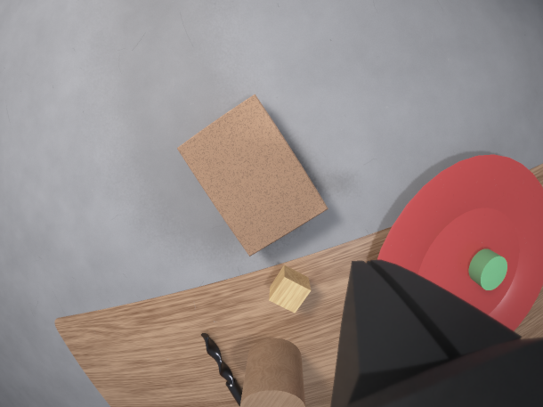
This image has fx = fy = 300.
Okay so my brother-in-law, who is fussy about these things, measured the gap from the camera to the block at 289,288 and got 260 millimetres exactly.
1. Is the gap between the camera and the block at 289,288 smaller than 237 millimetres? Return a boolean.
False
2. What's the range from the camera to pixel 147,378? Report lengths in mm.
That's 325 millimetres.
